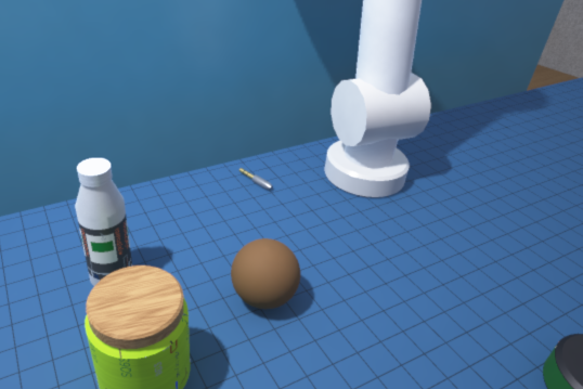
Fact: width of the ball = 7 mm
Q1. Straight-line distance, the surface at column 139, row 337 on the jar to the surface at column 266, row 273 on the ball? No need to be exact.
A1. They're about 15 centimetres apart.

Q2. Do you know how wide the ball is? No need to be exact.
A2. That 7 mm doesn't fit this picture. I'd estimate 7 centimetres.

